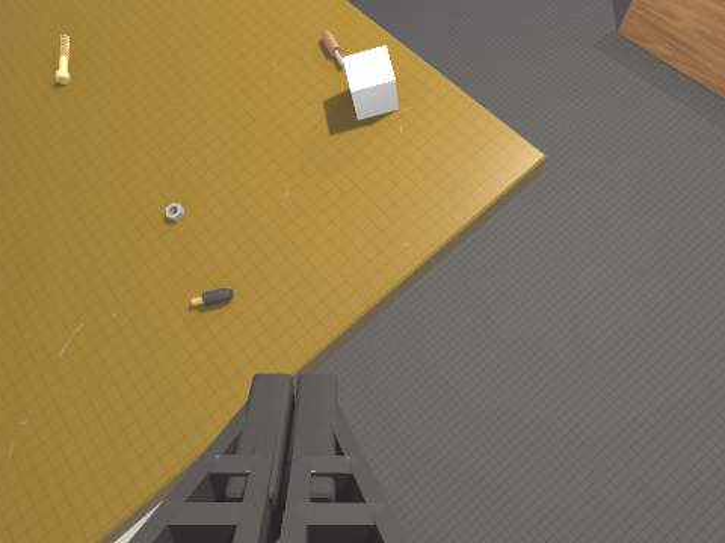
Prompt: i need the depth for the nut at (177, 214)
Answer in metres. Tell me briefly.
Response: Somewhere near 0.375 metres.

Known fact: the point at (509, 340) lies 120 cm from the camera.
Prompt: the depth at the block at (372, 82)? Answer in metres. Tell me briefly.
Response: 0.351 metres.

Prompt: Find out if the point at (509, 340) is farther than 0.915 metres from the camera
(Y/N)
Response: Y

